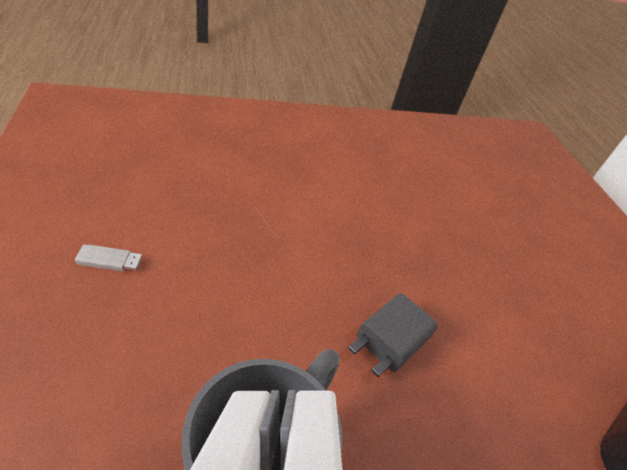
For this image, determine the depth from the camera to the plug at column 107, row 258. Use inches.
Approx. 13.1 inches.
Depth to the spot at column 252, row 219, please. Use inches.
Approx. 15.7 inches.
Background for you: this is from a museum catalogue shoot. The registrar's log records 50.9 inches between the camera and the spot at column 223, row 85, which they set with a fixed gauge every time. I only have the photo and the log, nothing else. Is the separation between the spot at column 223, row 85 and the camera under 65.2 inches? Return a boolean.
True
